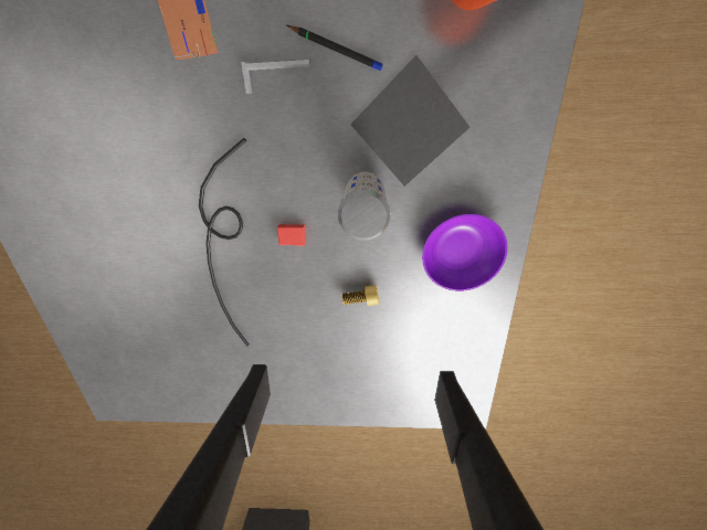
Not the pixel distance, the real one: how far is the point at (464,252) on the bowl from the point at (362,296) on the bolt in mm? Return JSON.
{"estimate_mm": 167}

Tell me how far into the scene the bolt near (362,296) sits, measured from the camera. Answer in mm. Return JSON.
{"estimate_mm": 470}

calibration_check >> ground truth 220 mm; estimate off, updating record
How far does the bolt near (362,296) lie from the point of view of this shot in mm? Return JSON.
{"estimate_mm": 220}

